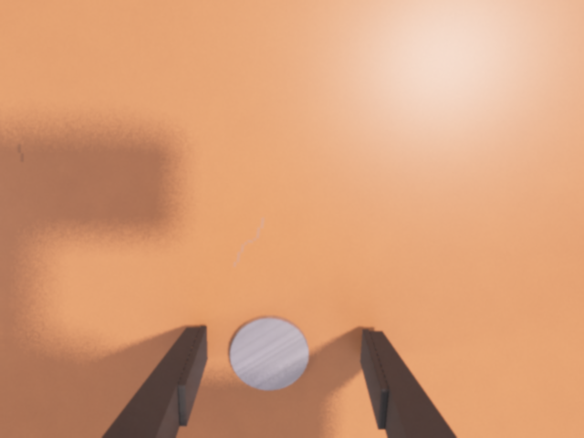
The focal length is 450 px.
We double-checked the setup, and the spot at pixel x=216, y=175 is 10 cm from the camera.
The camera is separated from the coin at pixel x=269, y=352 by 11 cm.
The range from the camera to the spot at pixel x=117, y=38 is 9 cm.
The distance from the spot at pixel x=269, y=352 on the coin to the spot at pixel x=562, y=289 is 7 cm.
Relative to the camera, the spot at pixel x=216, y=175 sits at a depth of 10 cm.
